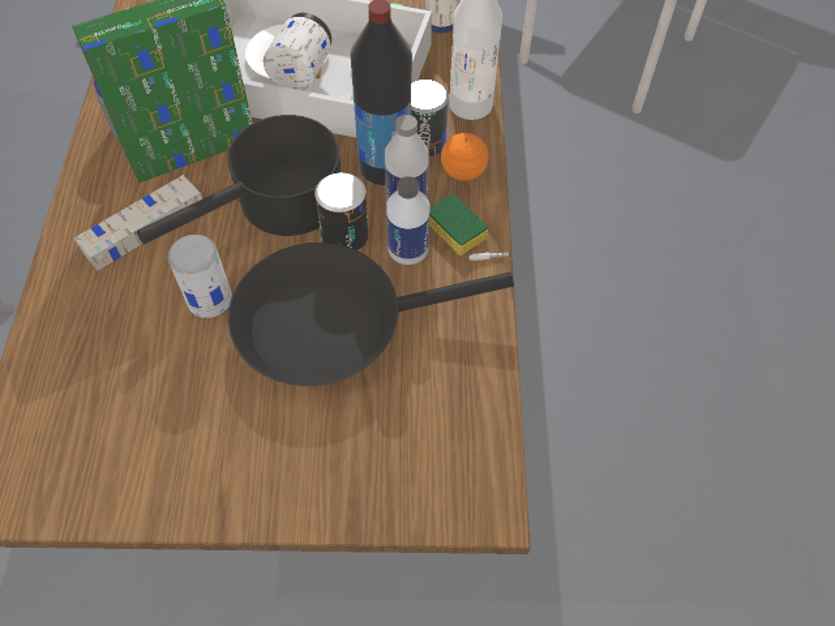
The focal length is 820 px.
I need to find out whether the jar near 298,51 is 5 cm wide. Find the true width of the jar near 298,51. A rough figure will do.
8 cm
